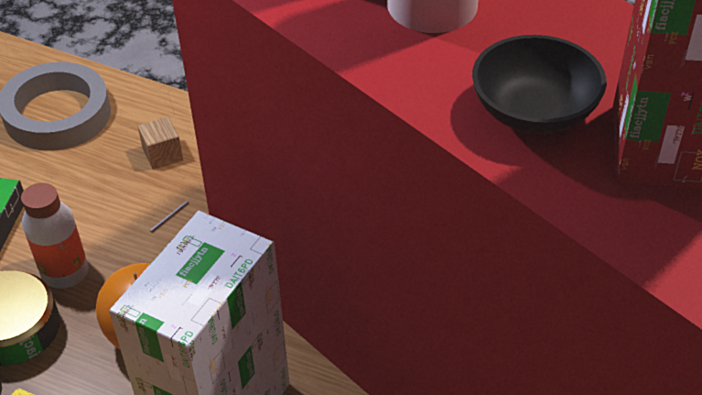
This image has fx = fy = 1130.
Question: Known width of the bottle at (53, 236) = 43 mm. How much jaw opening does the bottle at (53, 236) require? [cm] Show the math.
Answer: Real size = 4.3 cm (as stated)
No estimate is needed, so the answer is 4.3 cm.
